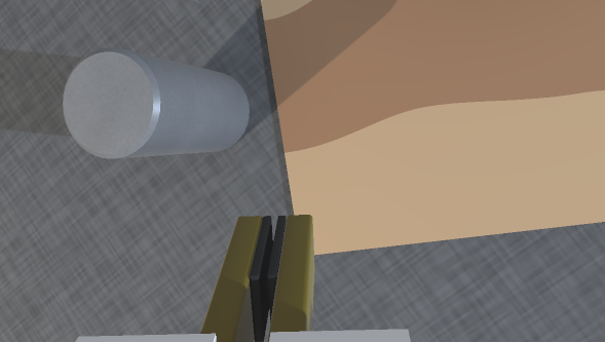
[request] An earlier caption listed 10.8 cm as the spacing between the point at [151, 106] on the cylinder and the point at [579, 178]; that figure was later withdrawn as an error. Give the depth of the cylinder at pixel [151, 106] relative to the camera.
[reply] Around 17.1 cm
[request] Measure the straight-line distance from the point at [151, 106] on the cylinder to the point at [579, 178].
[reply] Around 14.8 cm
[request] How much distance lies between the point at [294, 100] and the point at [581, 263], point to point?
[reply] Around 12.4 cm
